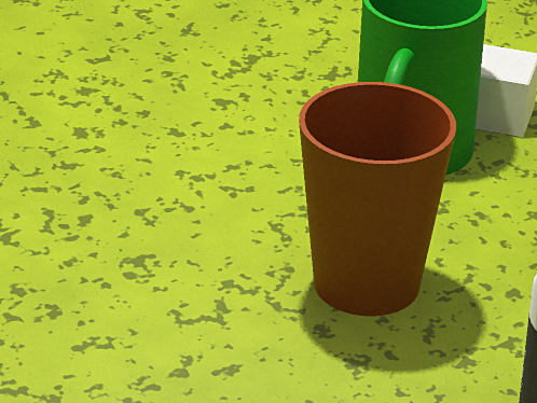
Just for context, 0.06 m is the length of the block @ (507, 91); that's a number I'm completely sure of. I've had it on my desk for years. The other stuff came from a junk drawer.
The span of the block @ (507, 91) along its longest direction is 0.06 m.
